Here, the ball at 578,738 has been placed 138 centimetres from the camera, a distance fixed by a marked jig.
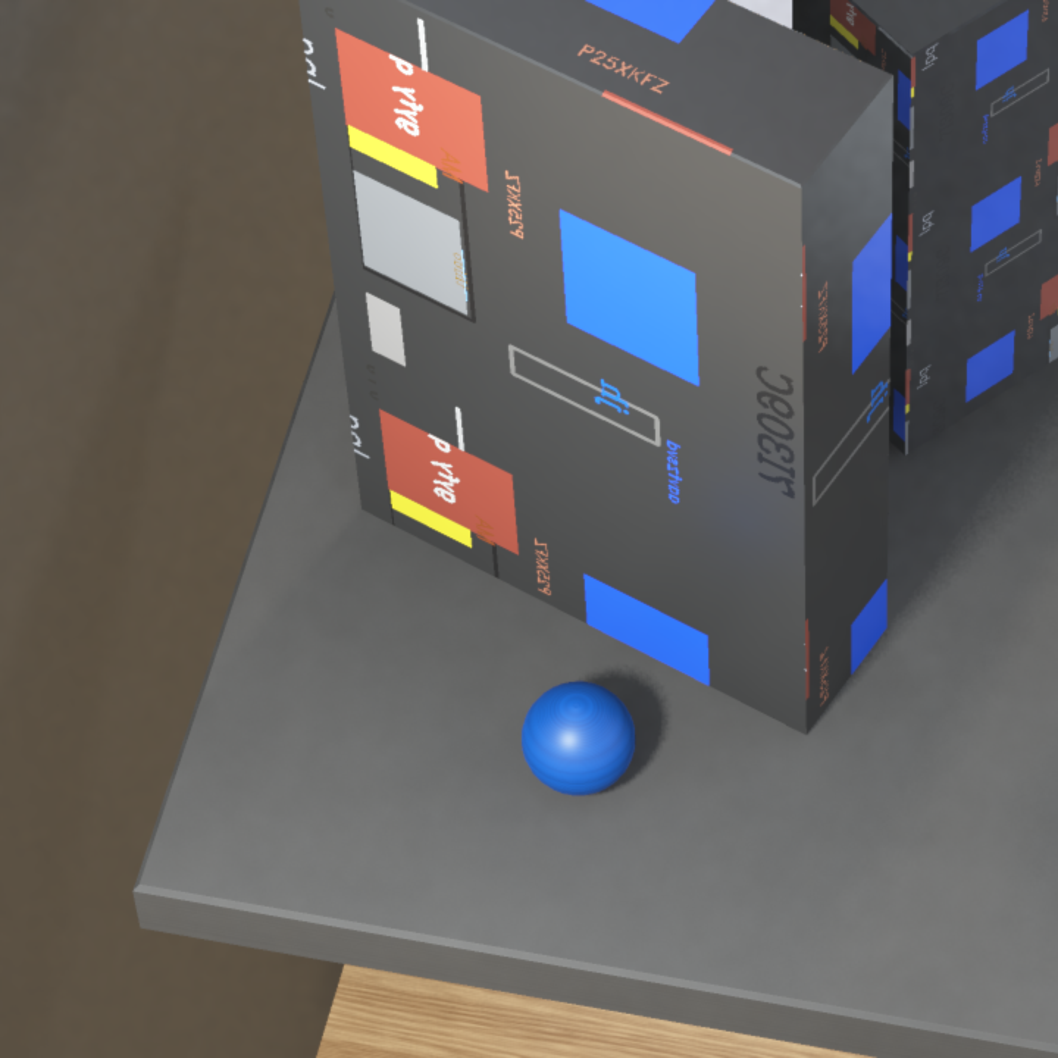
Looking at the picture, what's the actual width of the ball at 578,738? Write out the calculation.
Depth ≈ 138.0 cm (as stated)
Edge pixels: (522, 738), (634, 738)
Size in pixels = 634 - 522 = 112 px
Focal length ≈ 5160 px
Real size = depth * size in pixels / focal length = 138.0 * 112 / 5160 = 3.0 cm
